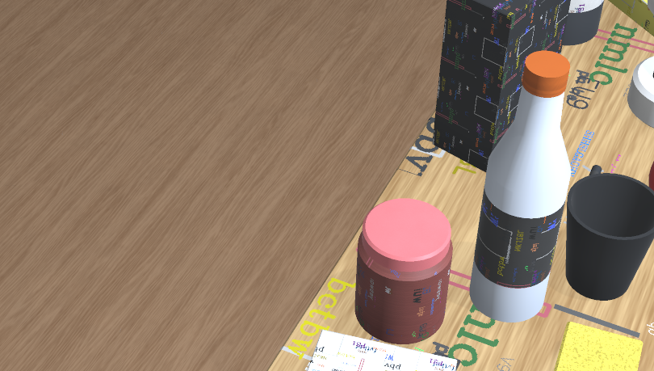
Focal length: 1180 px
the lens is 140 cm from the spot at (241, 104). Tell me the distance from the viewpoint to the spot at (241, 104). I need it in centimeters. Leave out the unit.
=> 140
